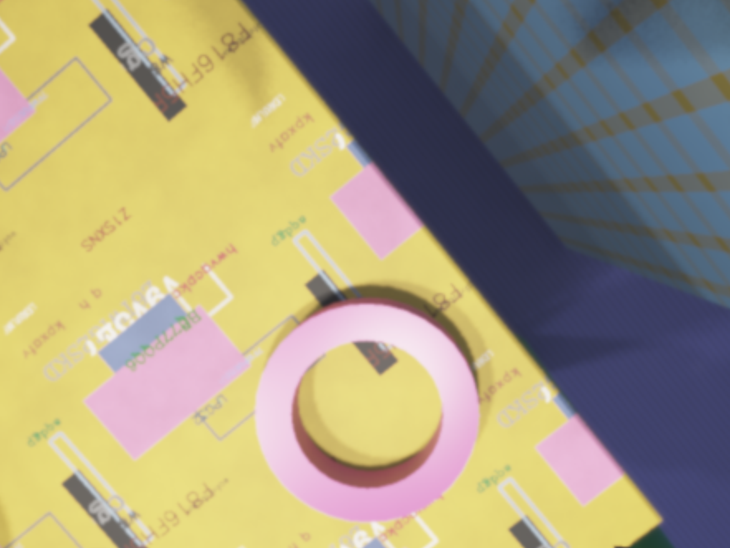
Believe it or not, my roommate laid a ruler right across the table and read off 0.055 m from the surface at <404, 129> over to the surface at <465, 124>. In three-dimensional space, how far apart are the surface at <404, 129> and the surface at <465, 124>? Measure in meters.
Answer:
0.055 metres.
